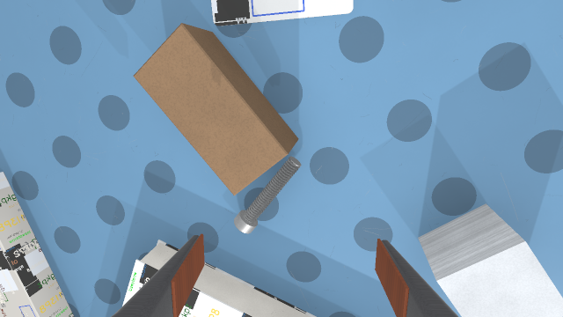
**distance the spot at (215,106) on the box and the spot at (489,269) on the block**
0.164 m

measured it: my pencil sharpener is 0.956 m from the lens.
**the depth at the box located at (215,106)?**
0.171 m

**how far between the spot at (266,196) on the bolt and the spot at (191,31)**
0.109 m

